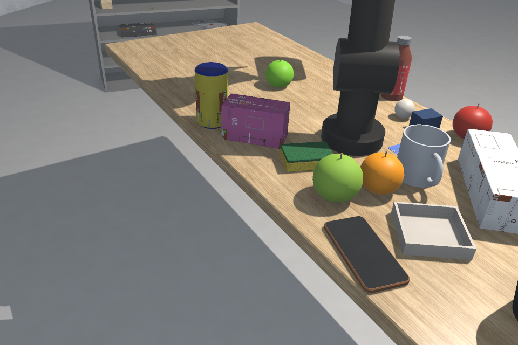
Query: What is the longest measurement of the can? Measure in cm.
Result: ~13.2 centimetres
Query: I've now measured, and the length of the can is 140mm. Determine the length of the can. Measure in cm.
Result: 14 centimetres
